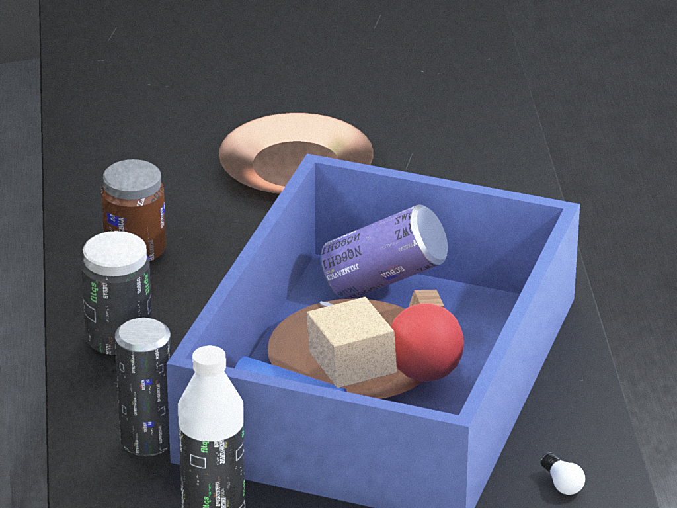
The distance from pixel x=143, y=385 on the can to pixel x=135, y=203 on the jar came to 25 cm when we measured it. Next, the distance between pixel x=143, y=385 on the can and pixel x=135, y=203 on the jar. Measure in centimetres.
25 cm
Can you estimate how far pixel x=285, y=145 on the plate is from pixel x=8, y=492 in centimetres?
Approx. 80 cm
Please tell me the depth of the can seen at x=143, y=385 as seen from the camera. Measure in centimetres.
Approx. 196 cm
